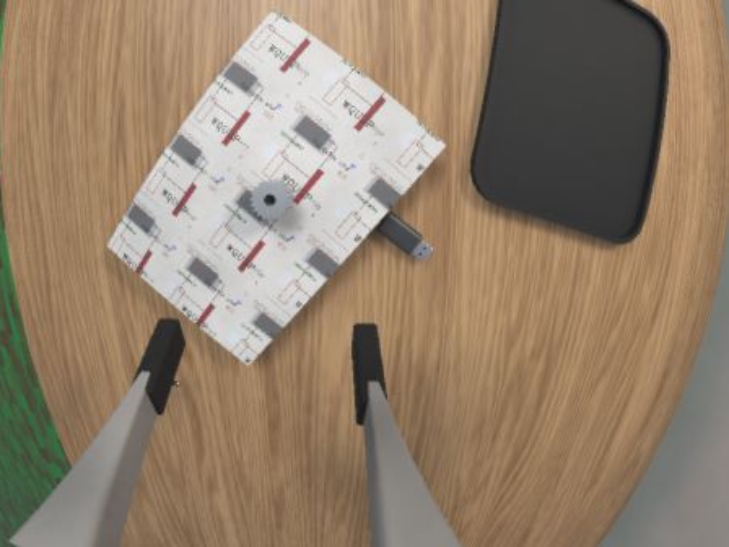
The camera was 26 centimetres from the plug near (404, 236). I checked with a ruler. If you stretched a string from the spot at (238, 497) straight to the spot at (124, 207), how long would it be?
30.2 centimetres.
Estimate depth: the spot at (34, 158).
24 centimetres.
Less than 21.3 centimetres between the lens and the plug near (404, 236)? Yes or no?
No.
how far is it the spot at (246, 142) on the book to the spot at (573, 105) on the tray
23.3 centimetres.
